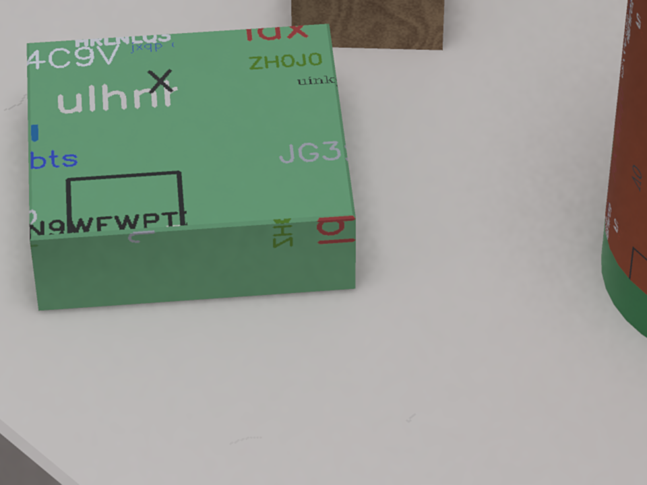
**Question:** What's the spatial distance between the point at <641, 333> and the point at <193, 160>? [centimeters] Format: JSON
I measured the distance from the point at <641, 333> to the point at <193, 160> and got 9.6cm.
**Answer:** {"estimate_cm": 9.6}

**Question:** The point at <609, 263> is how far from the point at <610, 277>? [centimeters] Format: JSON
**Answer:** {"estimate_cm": 0.3}

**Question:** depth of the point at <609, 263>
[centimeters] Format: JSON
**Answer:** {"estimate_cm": 51.9}

